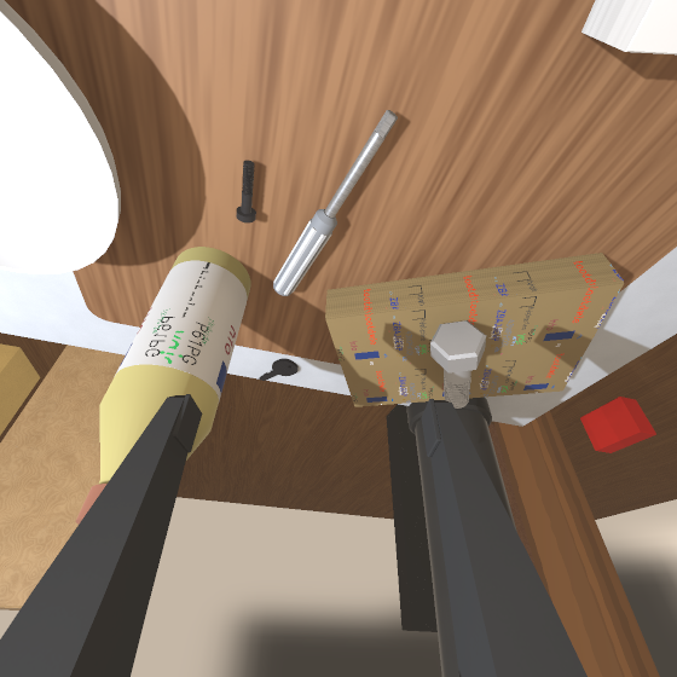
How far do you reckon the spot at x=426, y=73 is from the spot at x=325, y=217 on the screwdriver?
0.081 meters
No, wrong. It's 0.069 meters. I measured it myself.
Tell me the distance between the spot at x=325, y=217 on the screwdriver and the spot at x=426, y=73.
0.069 meters
